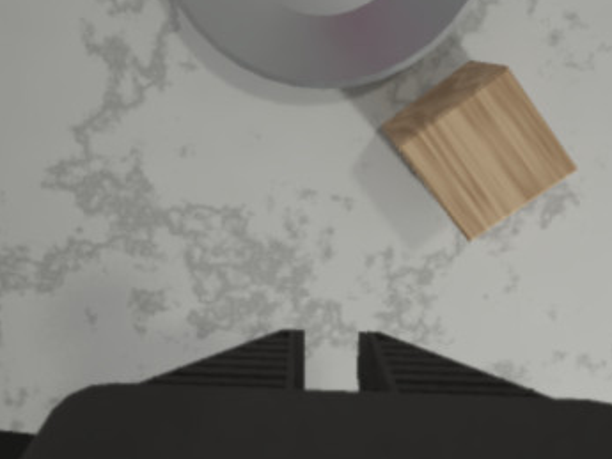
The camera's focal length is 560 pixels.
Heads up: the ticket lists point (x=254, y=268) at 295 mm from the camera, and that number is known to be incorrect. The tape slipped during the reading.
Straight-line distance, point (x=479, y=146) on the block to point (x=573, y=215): 96 mm.
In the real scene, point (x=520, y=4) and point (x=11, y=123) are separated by 256 mm, point to point.
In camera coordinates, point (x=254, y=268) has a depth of 300 mm.
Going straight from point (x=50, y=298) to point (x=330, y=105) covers 184 mm.
